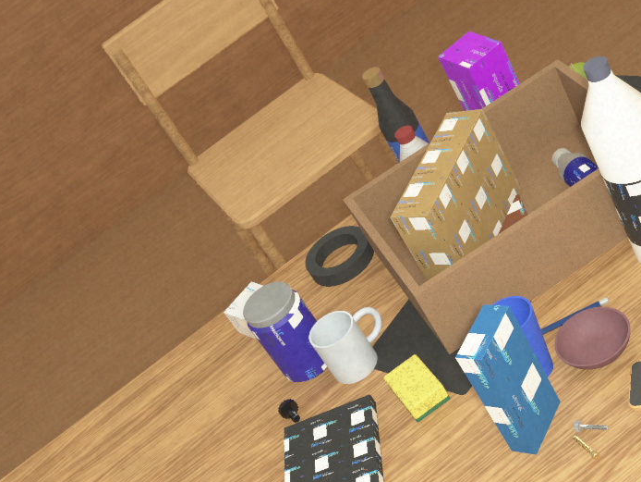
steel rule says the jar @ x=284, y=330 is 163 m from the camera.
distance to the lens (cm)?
It looks closer to 163cm, so I'd double-check that 163 m.
